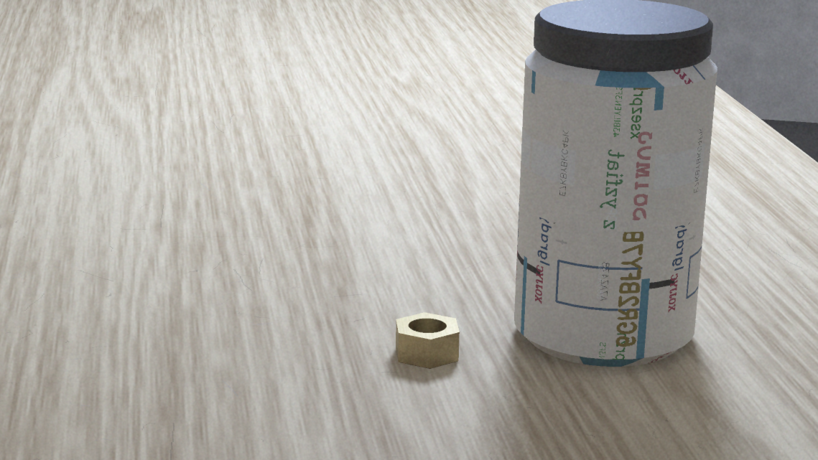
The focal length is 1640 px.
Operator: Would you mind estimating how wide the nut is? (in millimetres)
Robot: approximately 26 mm
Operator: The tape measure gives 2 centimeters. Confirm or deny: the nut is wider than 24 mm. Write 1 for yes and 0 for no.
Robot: 0
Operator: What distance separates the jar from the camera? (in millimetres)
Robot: approximately 498 mm
